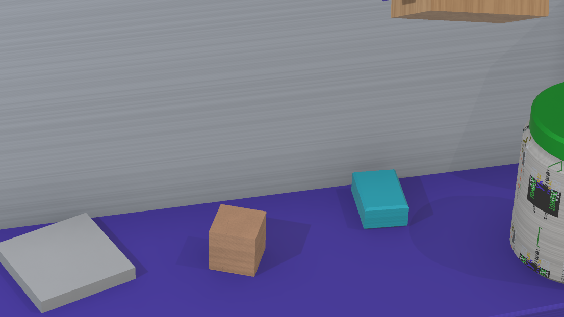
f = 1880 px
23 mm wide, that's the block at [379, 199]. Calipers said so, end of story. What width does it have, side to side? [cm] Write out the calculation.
Physical size: about 2.3 cm (given)
Answer: 2.3 cm
